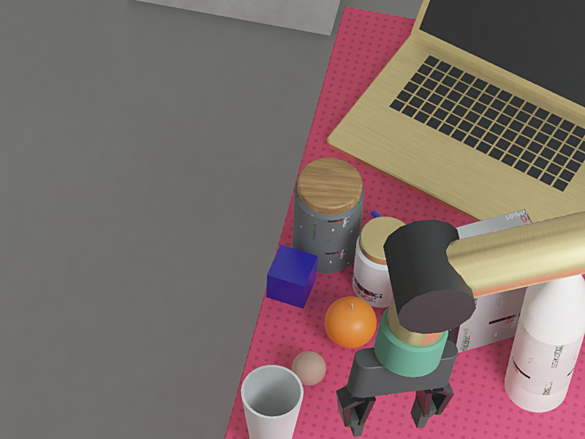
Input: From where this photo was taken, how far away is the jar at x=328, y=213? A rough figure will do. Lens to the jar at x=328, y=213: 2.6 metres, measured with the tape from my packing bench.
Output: 2.6 metres
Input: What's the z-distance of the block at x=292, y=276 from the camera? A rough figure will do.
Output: ~2.6 metres
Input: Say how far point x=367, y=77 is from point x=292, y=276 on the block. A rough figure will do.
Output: ~0.5 metres
